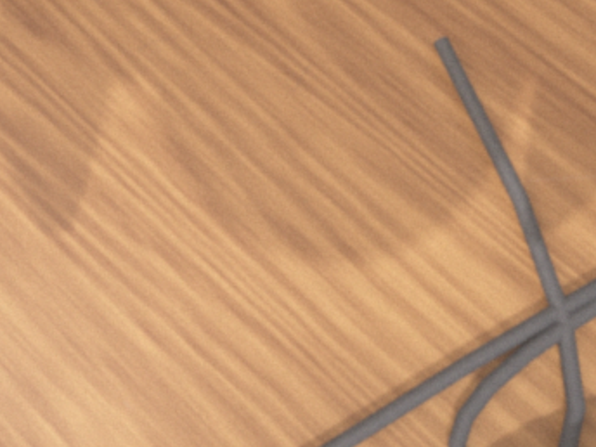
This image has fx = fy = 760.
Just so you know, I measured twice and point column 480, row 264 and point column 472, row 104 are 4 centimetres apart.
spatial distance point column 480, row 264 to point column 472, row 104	4 centimetres.
